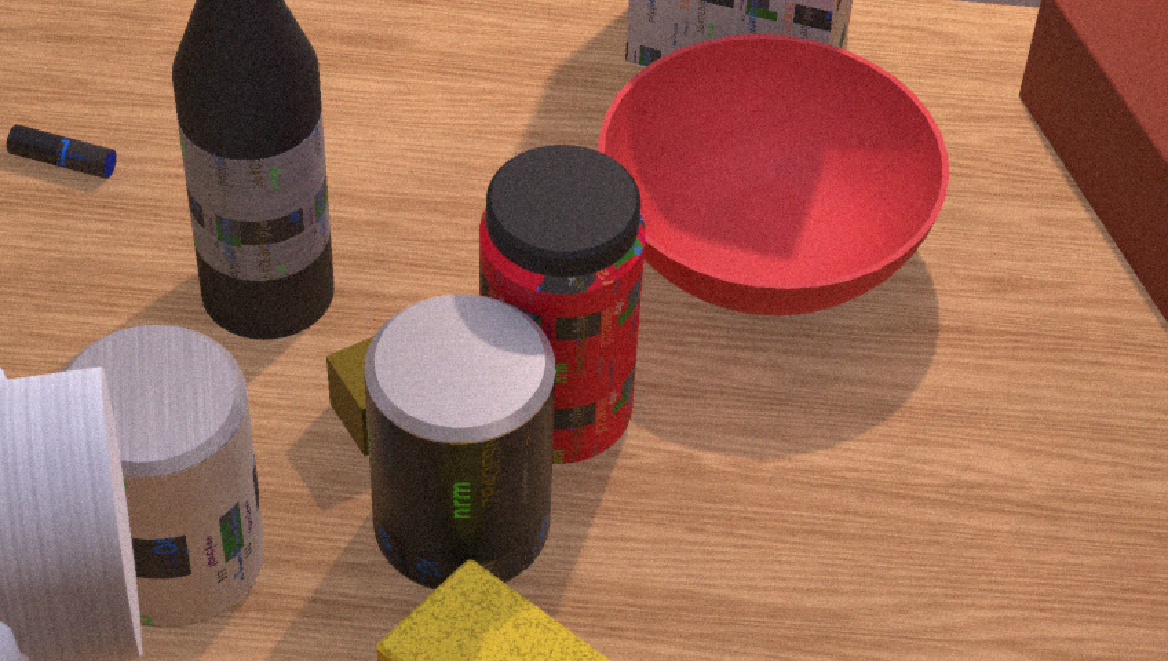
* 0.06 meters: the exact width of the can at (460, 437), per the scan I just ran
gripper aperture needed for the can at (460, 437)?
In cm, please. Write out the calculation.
Physical size = 6.0 cm, as given
No estimate is needed, so the answer is 6.0 cm.
